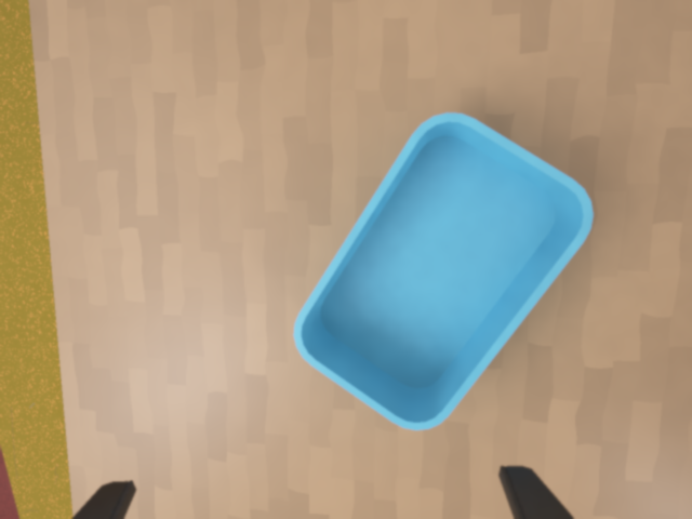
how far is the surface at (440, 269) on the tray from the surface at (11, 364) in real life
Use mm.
Approximately 236 millimeters.
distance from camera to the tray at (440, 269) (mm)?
That's 178 millimeters.
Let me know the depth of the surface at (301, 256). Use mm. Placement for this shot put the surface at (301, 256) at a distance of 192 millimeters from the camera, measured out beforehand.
Based on your figure, 192 millimeters.
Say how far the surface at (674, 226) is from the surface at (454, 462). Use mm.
Straight line: 133 millimeters.
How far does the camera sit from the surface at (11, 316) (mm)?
It's 227 millimeters away.
